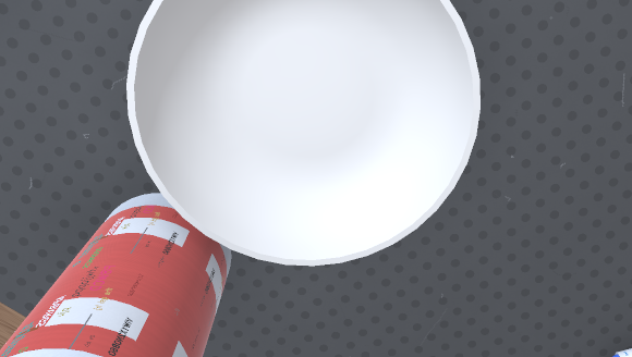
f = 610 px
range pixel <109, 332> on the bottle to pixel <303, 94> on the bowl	5 inches
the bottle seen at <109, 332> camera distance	8 inches
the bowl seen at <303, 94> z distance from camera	11 inches
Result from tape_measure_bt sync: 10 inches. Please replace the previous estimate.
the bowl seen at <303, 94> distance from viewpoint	10 inches
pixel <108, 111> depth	10 inches
